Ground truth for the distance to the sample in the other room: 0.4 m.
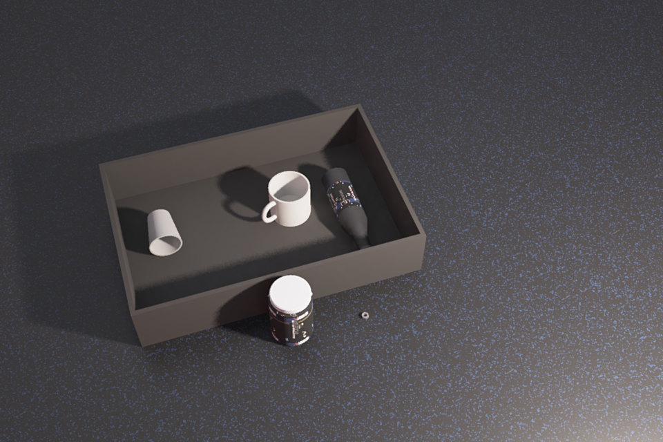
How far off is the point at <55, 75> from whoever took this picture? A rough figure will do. Maybe 2.1 m.
